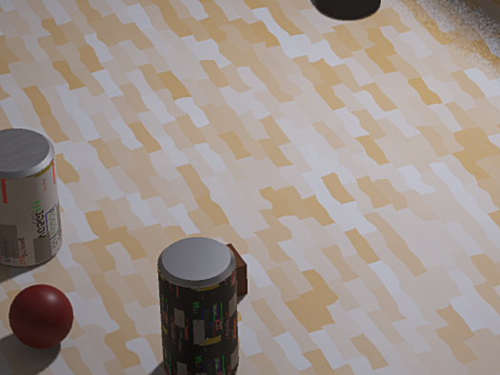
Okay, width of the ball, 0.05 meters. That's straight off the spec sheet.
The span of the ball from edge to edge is 0.05 meters.
